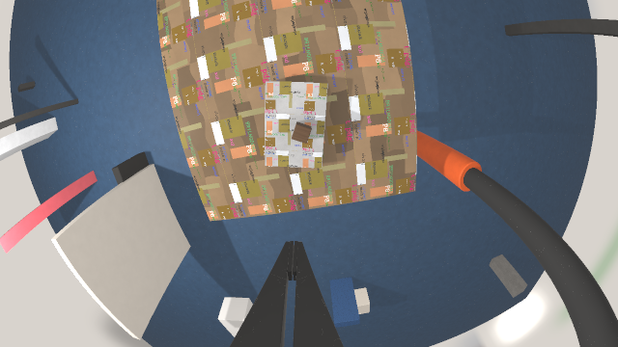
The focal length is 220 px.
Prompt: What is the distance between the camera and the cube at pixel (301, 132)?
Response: around 40.6 cm

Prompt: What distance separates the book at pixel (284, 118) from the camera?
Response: around 42.5 cm

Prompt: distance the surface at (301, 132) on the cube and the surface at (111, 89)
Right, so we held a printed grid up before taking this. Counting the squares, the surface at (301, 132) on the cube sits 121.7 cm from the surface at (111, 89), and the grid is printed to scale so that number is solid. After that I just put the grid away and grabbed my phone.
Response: 121.7 cm

